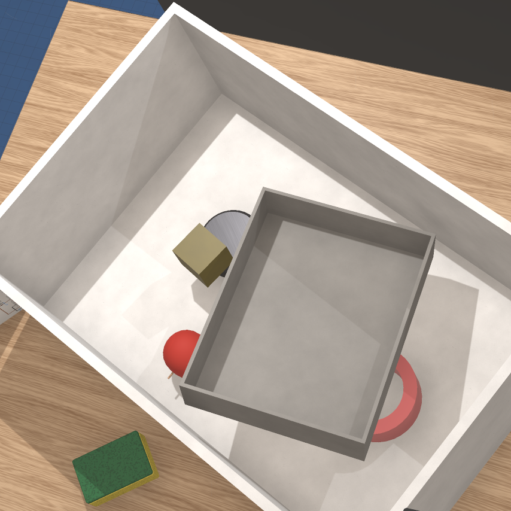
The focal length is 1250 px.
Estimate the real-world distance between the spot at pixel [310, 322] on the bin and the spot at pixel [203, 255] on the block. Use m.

0.16 m

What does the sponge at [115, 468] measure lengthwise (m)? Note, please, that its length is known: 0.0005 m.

That 0.0005 m doesn't fit this picture. I'd estimate 0.1 m.

